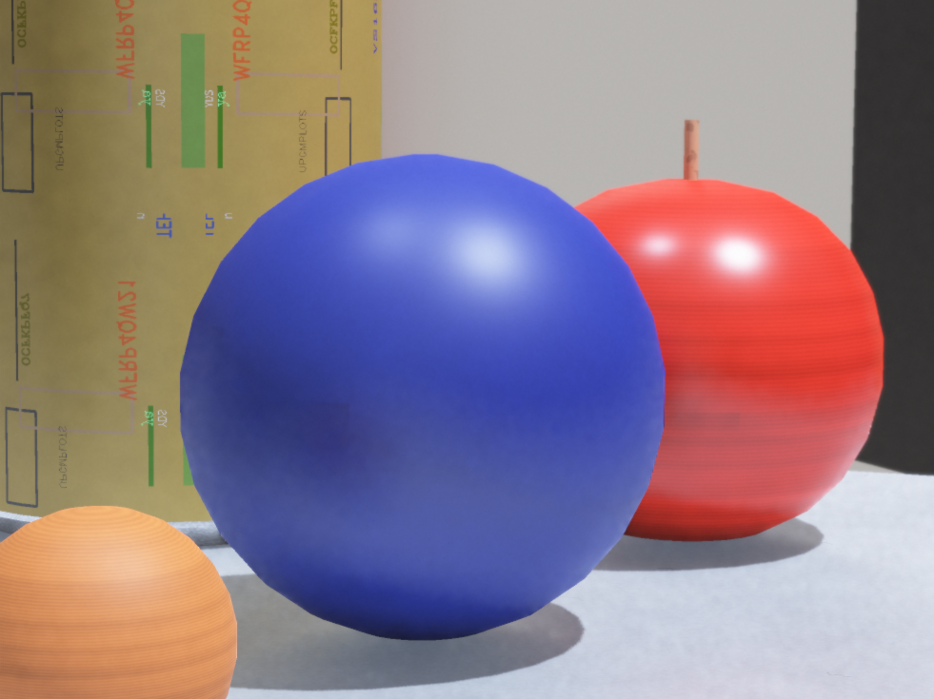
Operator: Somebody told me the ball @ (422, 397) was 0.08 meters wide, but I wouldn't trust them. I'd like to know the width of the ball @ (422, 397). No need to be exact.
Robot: approximately 0.06 meters
